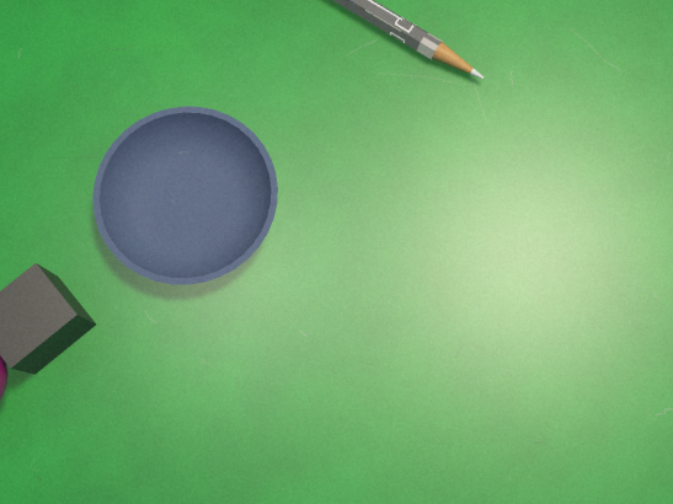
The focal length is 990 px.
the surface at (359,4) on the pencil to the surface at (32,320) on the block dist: 208mm
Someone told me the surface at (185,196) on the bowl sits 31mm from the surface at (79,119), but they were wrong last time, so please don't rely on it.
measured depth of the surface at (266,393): 440mm
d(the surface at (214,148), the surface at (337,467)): 155mm
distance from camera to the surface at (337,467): 434mm
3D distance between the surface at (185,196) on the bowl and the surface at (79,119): 65mm
